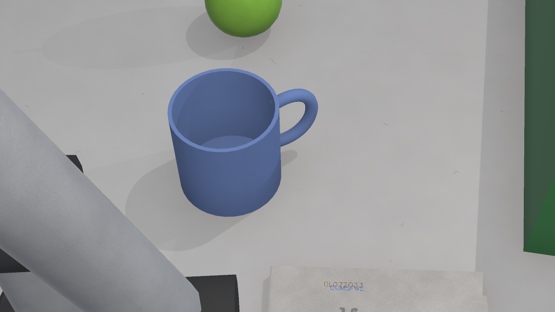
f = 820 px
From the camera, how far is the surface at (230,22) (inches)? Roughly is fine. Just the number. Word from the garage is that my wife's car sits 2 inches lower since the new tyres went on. 28
